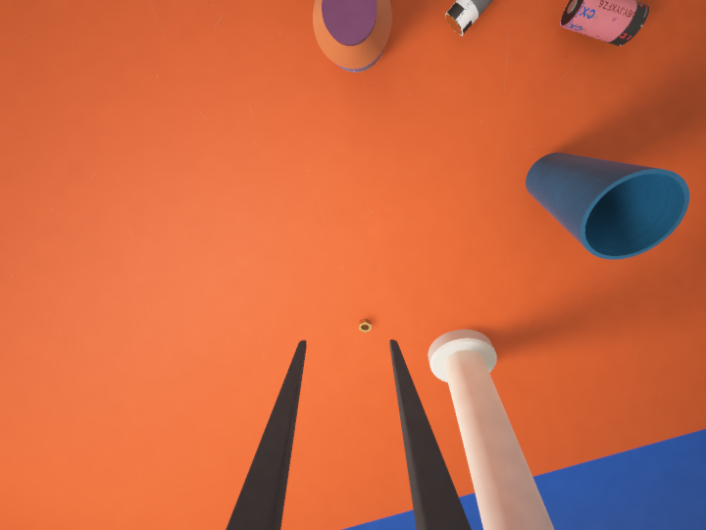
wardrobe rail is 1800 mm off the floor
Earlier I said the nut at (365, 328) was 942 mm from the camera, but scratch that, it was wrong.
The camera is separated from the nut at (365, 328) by 414 mm.
